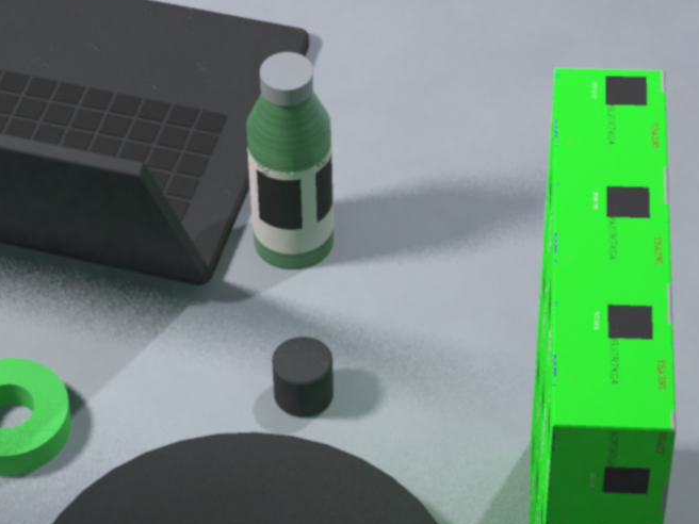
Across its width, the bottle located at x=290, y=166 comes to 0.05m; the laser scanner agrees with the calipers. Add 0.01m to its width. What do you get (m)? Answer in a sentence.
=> That comes to 0.06m.
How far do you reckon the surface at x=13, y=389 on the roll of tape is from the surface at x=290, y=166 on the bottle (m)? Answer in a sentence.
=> Taking depth into account, the surface at x=13, y=389 on the roll of tape and the surface at x=290, y=166 on the bottle are 0.21m apart.
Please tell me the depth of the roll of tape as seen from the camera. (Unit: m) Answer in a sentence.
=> In camera coordinates, the roll of tape has a depth of 1.61m.
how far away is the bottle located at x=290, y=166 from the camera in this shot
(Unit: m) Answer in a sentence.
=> The distance from the camera to the bottle located at x=290, y=166 is 1.6m.
